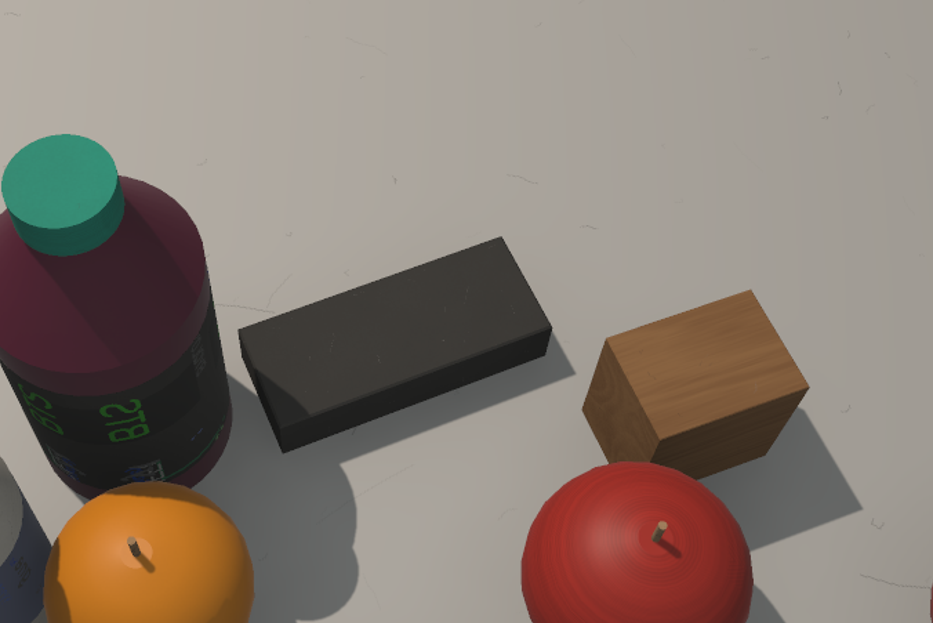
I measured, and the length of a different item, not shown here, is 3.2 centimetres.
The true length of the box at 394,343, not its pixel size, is 10 centimetres.
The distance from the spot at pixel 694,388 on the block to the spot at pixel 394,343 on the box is 10 centimetres.
